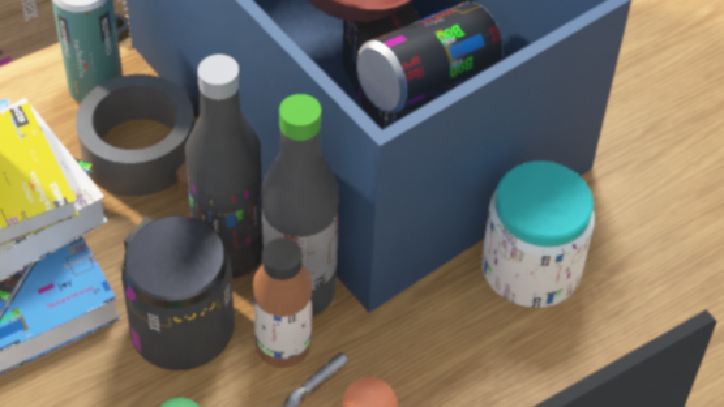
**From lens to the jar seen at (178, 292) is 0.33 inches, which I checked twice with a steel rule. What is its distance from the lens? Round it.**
That 0.33 inches doesn't fit this picture. I'd estimate 42 inches.

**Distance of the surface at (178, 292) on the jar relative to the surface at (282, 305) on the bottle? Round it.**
Around 3 inches

